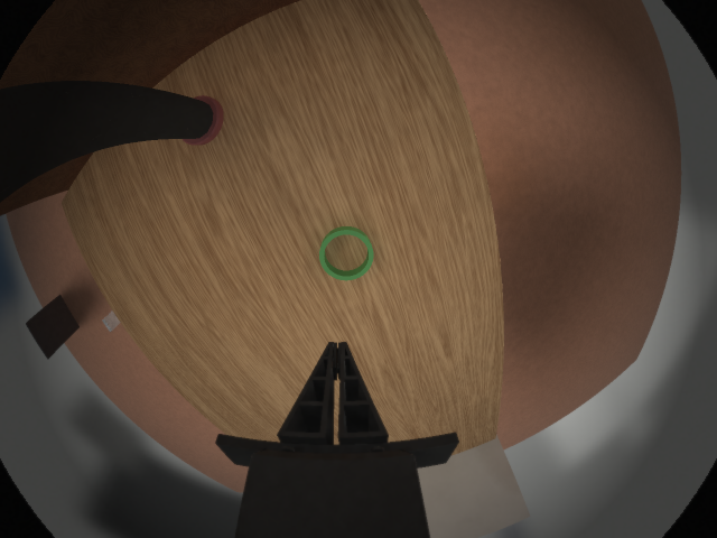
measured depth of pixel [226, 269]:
0.45 m.
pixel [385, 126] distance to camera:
0.361 m.
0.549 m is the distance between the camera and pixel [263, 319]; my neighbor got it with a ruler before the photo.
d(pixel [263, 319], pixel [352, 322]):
0.206 m.
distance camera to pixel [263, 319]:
0.549 m.
